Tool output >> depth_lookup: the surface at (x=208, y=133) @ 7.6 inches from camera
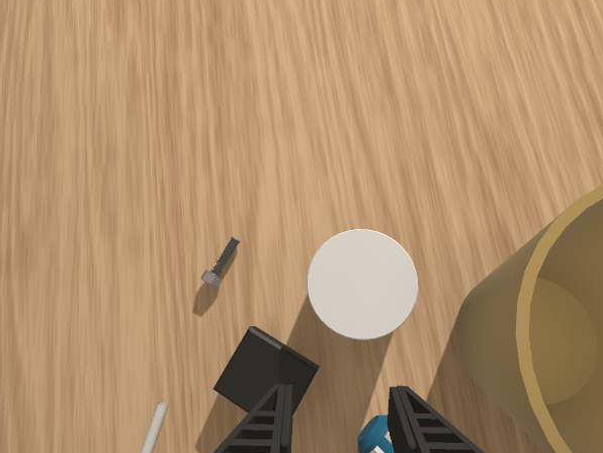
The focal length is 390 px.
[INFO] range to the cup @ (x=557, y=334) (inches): 6
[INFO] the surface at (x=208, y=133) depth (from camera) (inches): 7.6
